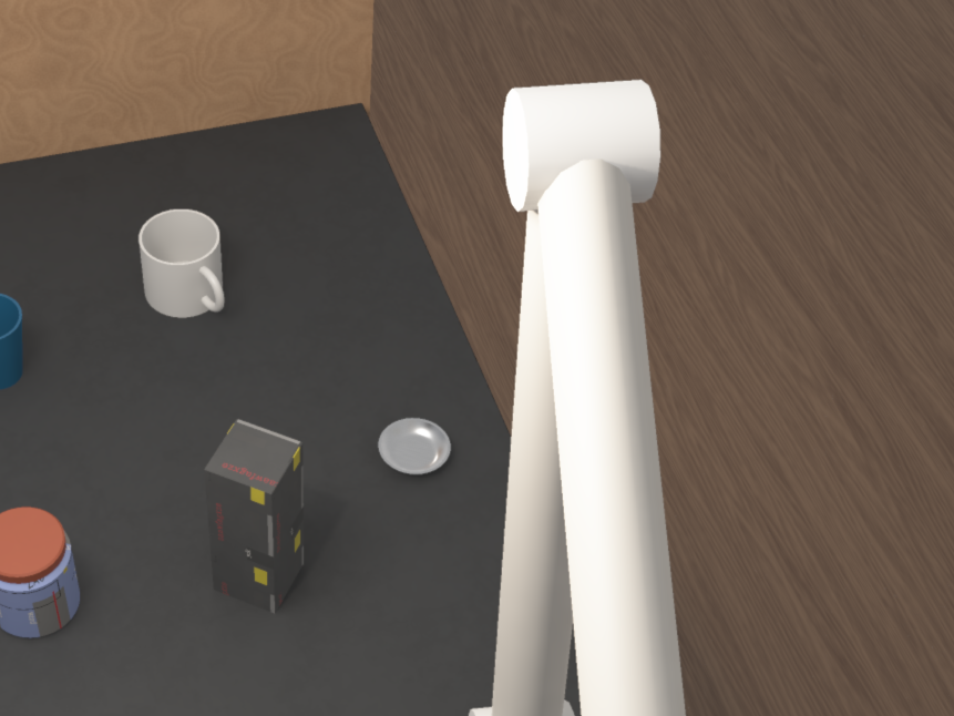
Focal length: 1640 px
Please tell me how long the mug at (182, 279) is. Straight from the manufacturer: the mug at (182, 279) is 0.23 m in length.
0.23 m
